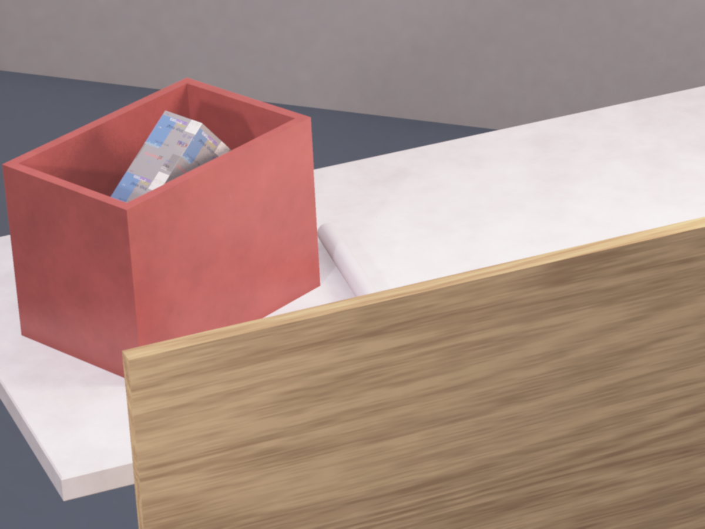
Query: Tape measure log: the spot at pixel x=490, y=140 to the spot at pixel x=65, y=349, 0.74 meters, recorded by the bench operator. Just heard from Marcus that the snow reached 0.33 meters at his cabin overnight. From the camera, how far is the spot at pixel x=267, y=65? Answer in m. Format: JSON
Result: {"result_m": 6.13}
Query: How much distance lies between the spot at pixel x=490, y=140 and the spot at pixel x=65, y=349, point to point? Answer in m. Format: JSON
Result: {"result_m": 0.74}
